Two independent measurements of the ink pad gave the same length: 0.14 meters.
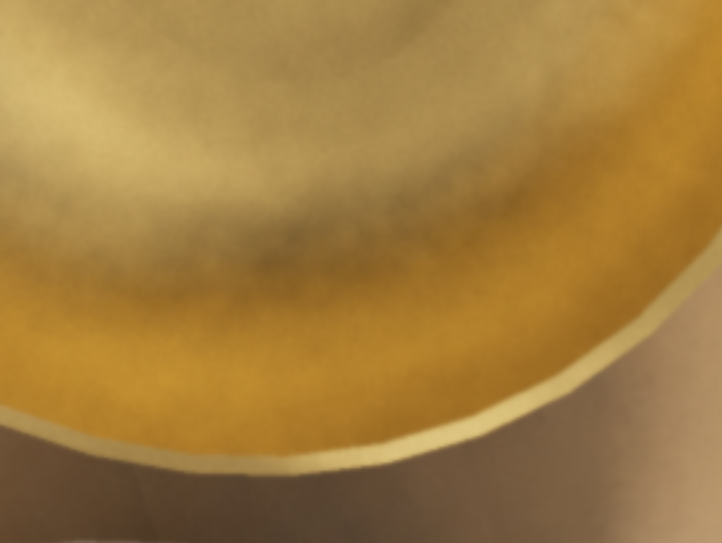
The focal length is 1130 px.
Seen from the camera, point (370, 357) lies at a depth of 0.18 meters.
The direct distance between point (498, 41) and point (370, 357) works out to 0.056 meters.
